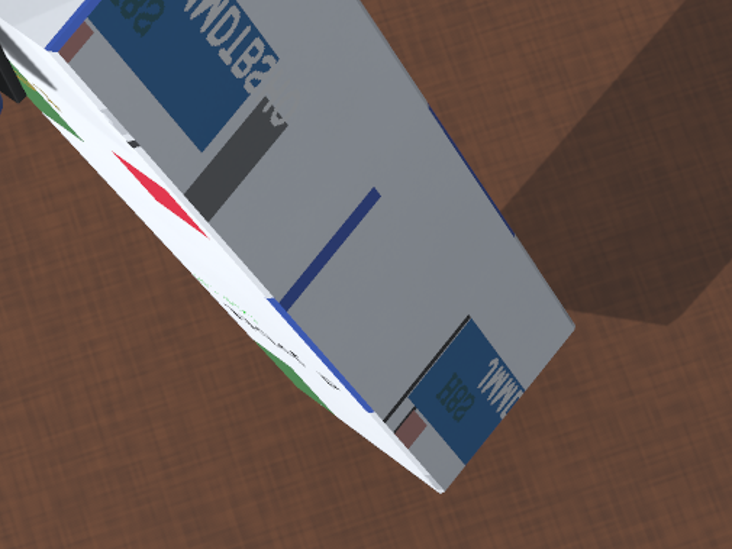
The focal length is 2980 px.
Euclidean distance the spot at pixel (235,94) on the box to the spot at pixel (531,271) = 0.12 m.
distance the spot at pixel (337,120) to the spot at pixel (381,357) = 0.06 m.
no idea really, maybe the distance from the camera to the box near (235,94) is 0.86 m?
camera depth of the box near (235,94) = 0.44 m.
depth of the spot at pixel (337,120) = 0.47 m.
